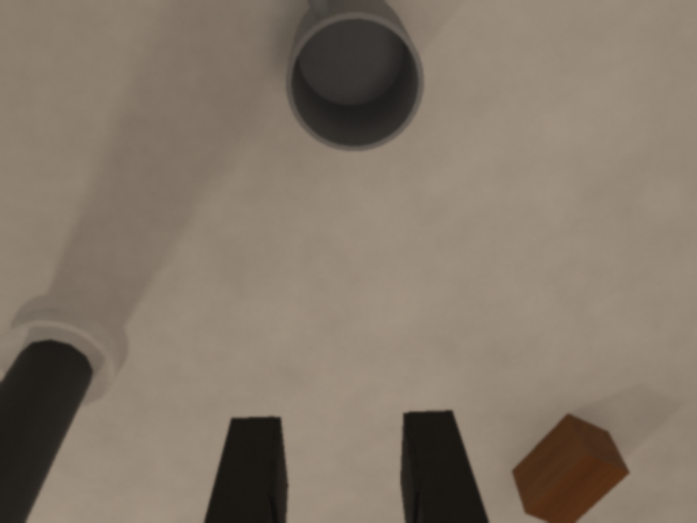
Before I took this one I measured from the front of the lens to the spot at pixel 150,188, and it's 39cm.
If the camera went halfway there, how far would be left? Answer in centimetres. 19.5
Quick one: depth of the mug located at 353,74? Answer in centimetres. 35.5
